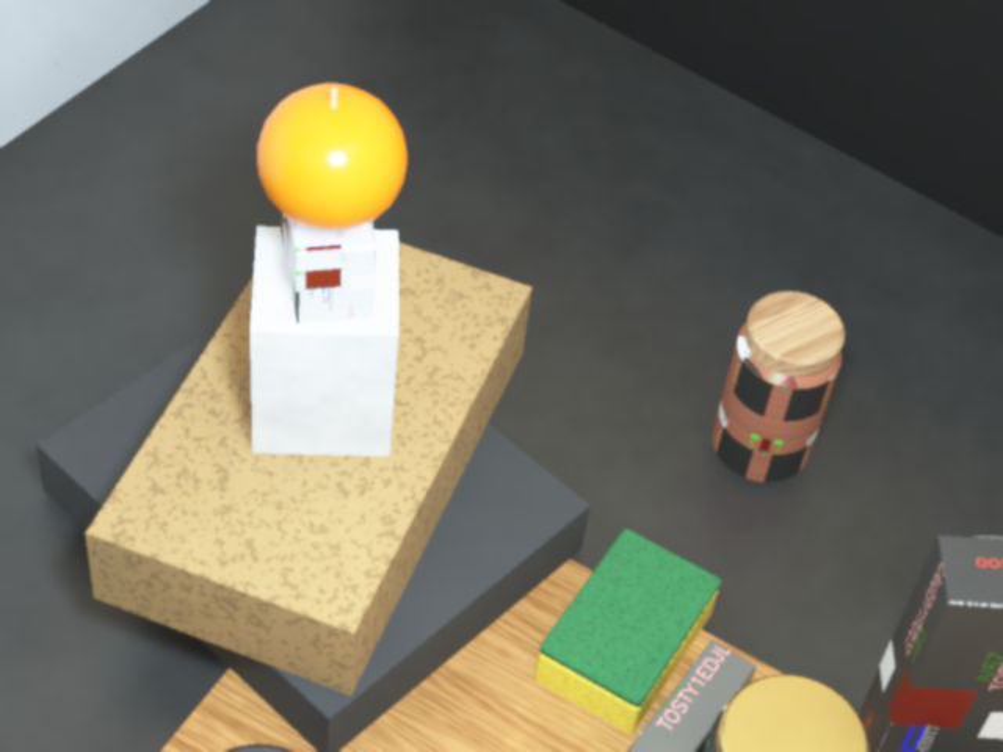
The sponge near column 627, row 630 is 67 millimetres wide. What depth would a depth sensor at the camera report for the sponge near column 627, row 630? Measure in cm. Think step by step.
True size = 6.7 cm (your figure)
Opposite edges: (576, 596), (677, 662)
Apparent size = sqrt((677 - 576)**2 + (662 - 596)**2) = 121 px
Focal length ~ 1940 px
Depth = focal length * true size / apparent size = 1940 * 6.7 / 121 = 107.4 cm
